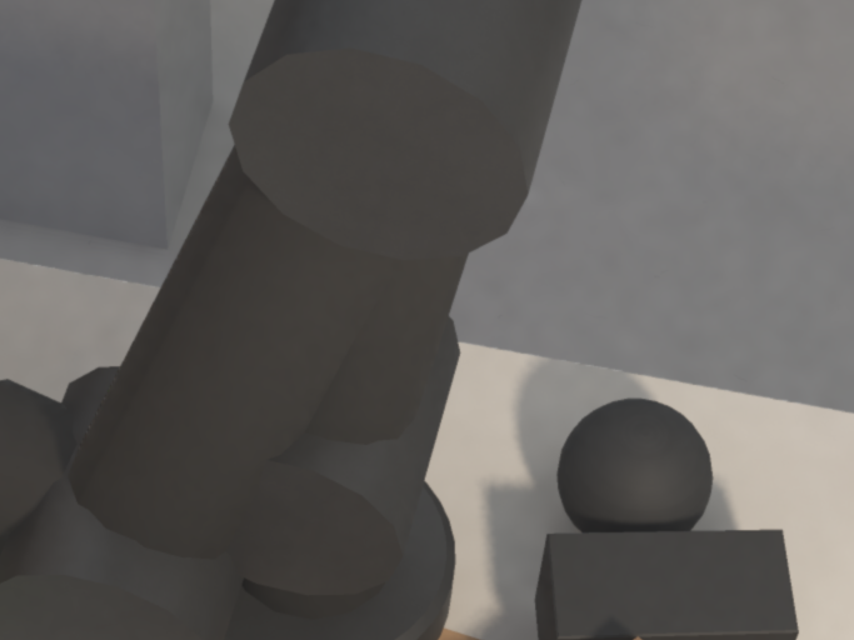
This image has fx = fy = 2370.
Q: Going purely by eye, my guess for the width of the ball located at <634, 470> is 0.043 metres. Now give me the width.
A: 0.064 metres
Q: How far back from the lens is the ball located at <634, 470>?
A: 0.98 metres
